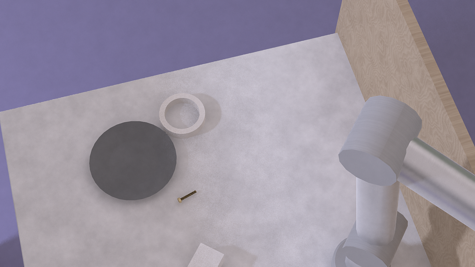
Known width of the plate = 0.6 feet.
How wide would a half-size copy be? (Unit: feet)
0.3
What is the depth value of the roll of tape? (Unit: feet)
5.6
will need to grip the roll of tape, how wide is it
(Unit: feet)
0.3
